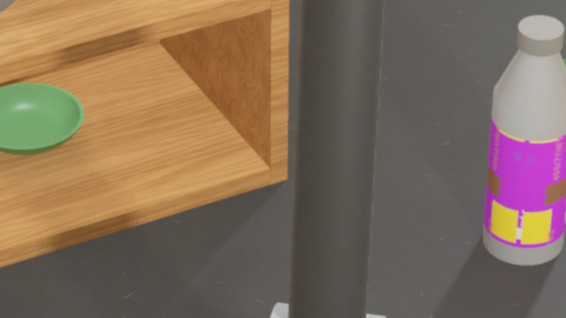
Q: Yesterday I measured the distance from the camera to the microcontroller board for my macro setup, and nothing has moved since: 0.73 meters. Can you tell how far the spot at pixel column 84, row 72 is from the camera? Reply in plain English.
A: Relative to the camera, the spot at pixel column 84, row 72 sits at a depth of 1.8 meters.
